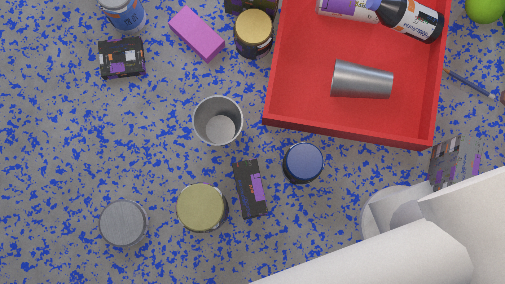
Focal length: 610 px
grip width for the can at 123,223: 8.8 centimeters
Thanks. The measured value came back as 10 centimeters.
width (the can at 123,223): 10 centimeters
